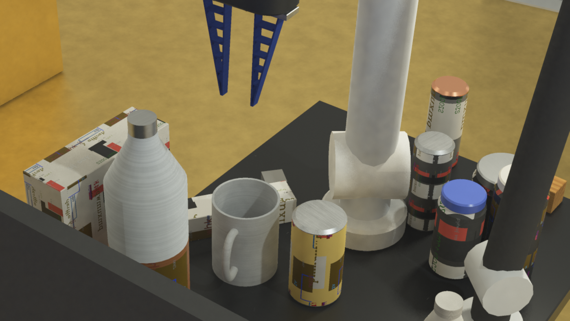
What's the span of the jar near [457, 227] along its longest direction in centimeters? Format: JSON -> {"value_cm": 12.9}
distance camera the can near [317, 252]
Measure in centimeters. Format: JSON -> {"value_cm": 122.4}
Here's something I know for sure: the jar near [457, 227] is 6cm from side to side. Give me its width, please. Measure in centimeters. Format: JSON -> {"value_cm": 6}
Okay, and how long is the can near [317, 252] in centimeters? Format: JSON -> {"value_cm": 13.4}
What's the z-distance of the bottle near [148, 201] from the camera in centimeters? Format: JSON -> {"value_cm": 106.6}
